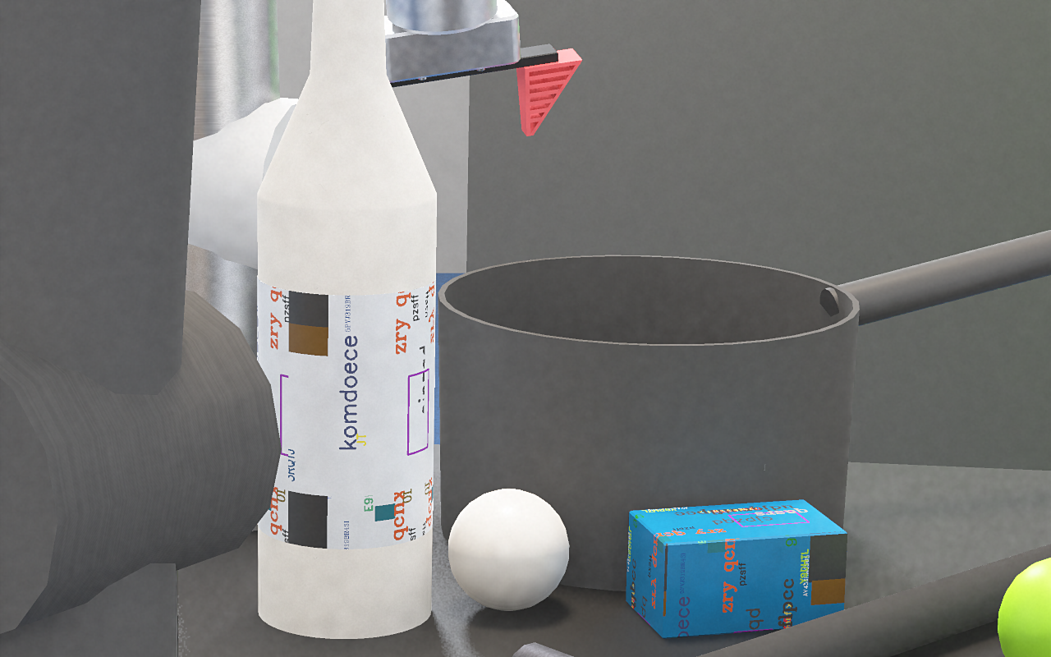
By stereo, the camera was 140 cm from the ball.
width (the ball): 6 cm.
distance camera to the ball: 140 cm.
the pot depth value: 144 cm.
